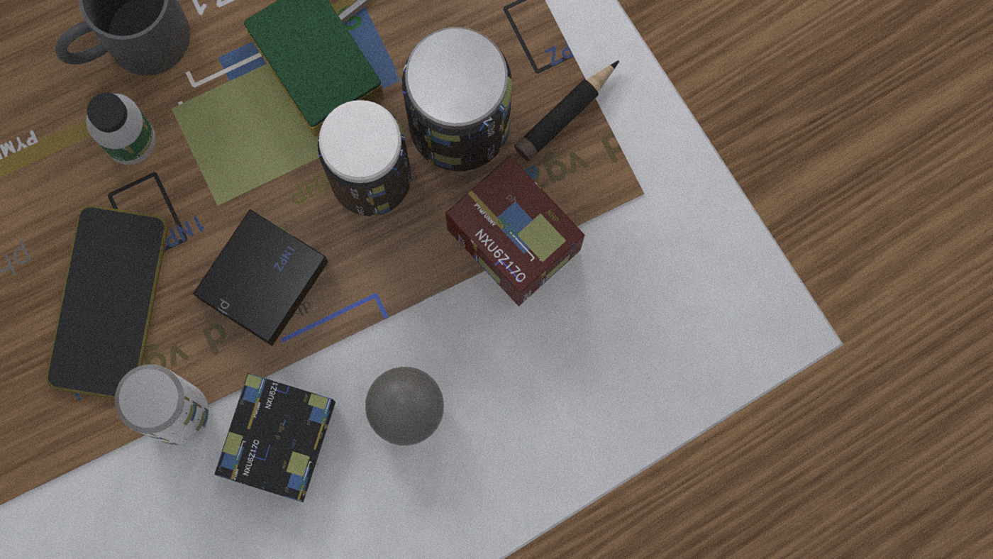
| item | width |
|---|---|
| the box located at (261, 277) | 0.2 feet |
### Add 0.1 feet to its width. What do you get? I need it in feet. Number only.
0.3

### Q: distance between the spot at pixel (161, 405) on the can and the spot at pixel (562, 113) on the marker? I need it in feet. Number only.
1.1

